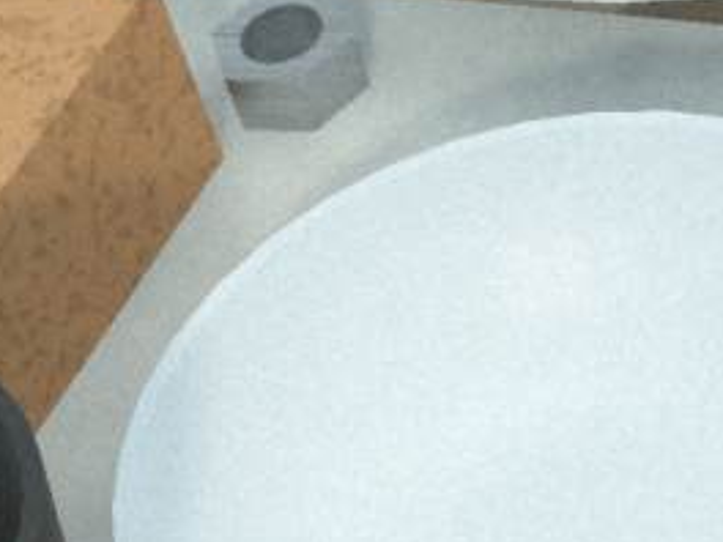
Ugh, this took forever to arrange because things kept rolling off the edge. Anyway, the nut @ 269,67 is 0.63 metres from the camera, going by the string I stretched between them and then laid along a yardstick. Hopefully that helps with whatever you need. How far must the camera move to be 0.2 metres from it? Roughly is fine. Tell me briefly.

Going by the figure you gave, it's 0.43 metres.

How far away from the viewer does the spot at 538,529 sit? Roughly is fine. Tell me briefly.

It's 0.56 metres away.

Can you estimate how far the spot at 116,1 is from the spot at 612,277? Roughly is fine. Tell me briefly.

It comes to 0.09 metres.

